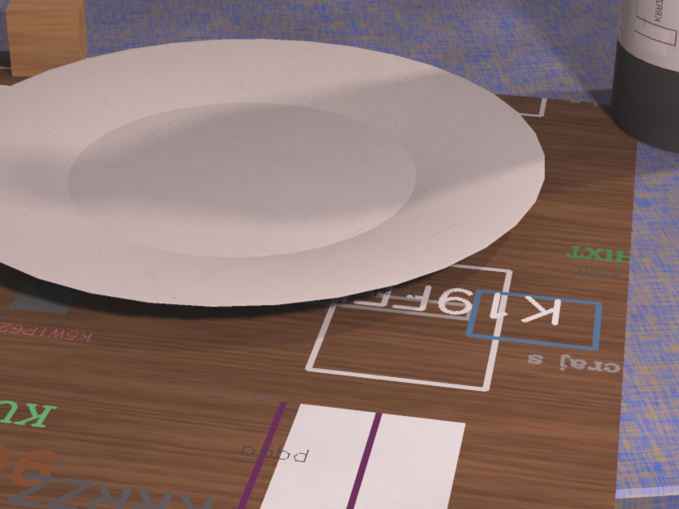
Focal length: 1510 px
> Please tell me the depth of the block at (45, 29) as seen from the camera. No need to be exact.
0.76 m
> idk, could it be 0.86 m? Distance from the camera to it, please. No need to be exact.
0.76 m
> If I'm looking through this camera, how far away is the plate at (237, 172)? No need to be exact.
0.67 m
